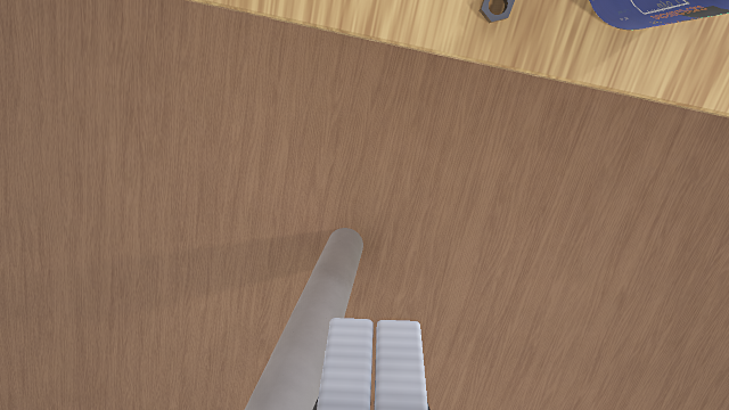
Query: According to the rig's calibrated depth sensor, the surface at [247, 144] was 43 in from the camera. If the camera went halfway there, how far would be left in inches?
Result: 21.5 in
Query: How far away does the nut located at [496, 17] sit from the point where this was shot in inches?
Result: 12.1 in
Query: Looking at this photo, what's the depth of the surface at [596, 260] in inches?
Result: 42.8 in
